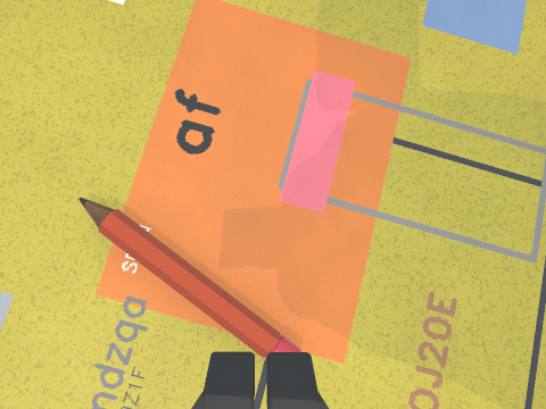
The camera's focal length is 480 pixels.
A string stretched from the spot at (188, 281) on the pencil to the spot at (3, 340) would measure 0.07 m.
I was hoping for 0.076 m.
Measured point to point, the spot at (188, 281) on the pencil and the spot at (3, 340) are 0.07 m apart.
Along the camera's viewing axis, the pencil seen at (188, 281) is 0.171 m out.
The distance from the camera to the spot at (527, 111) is 0.214 m.
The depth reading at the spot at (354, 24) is 0.212 m.
